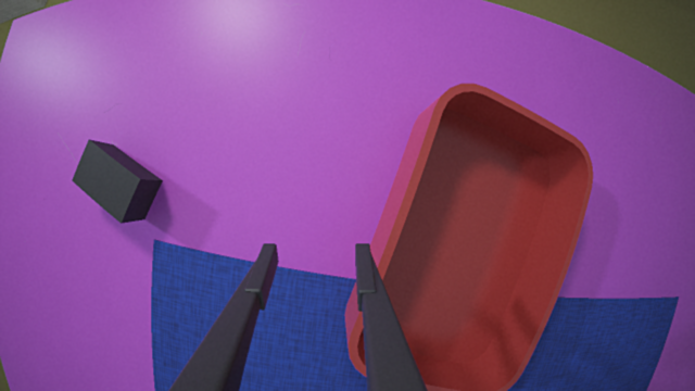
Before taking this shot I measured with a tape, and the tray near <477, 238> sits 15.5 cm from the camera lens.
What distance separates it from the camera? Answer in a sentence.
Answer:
That's given as 15.5 cm.
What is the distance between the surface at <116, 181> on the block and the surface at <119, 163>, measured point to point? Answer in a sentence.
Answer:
I get 0.9 cm.
